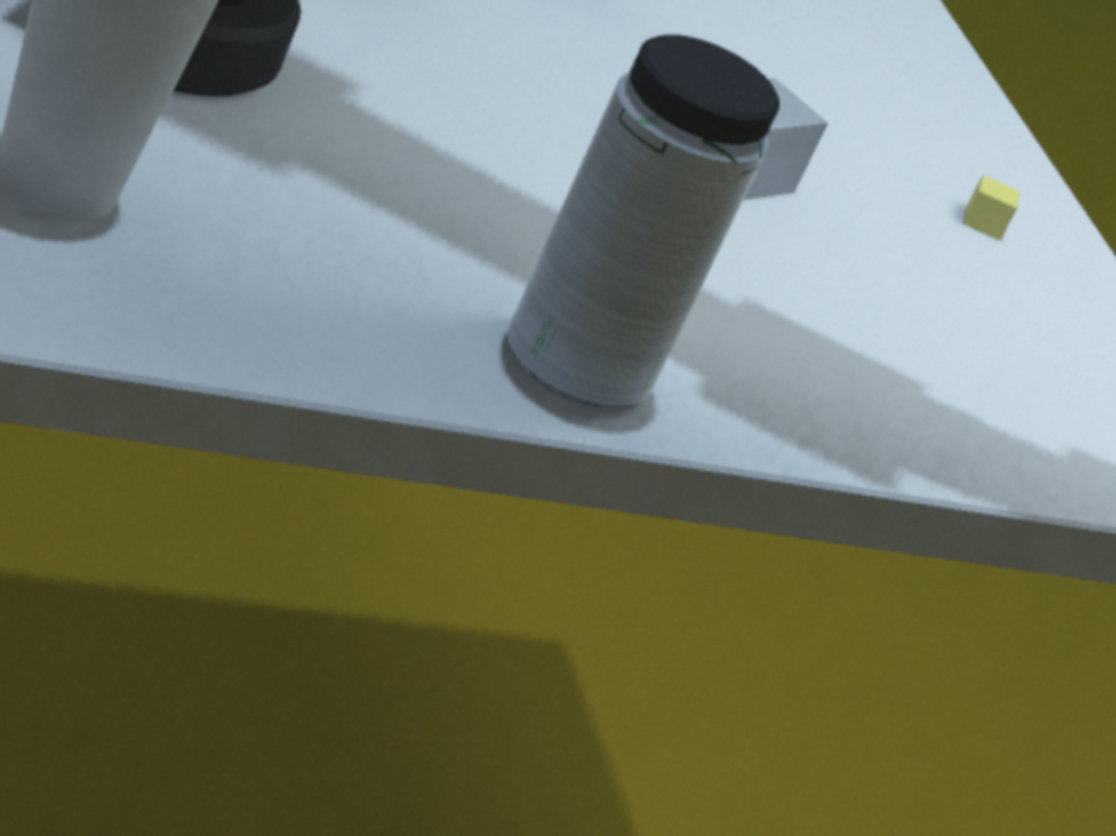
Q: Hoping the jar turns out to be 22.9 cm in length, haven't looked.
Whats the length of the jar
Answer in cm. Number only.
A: 15.5
